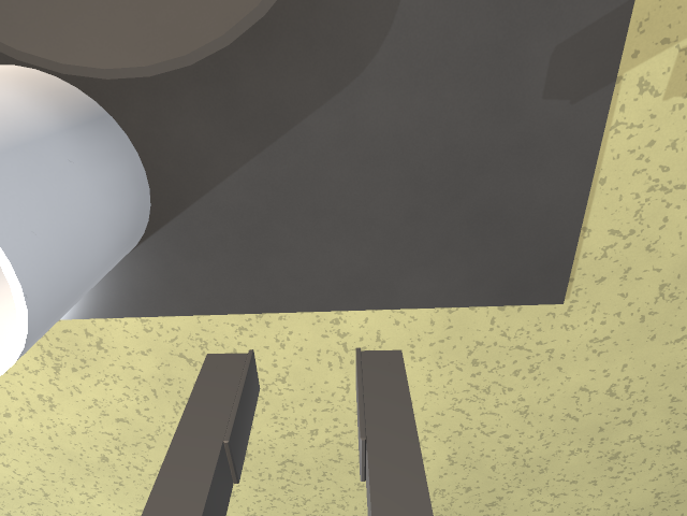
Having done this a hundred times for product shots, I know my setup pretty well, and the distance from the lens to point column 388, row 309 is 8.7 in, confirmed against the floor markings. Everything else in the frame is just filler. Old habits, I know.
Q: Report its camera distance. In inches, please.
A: 8.7 in
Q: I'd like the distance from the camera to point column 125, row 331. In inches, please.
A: approx. 9.4 in
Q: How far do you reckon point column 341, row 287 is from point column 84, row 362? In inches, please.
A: approx. 6.7 in
